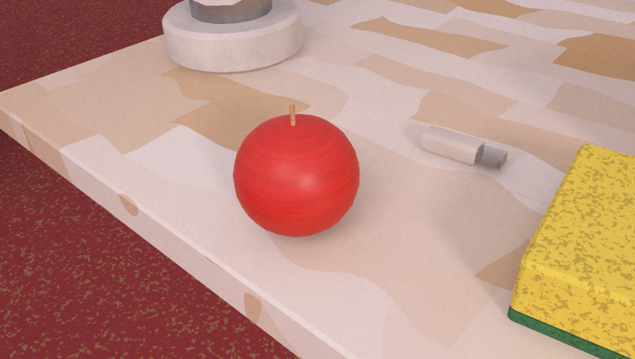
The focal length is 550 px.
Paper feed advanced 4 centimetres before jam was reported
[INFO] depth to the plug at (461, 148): 33 centimetres
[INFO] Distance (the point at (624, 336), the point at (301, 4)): 48 centimetres
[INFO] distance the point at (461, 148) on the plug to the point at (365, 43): 20 centimetres
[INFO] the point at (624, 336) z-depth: 21 centimetres
